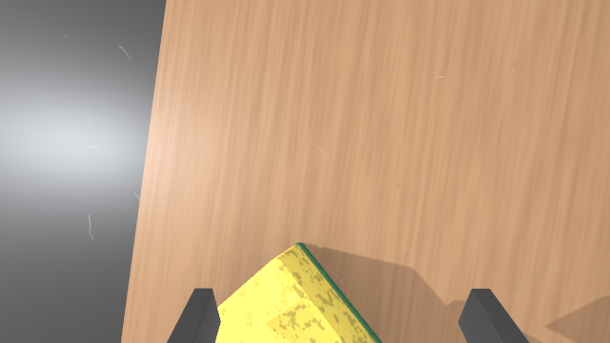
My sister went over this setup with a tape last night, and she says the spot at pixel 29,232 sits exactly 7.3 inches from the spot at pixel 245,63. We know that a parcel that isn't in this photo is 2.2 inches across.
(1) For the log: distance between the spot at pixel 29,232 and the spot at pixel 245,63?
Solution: 7.3 inches
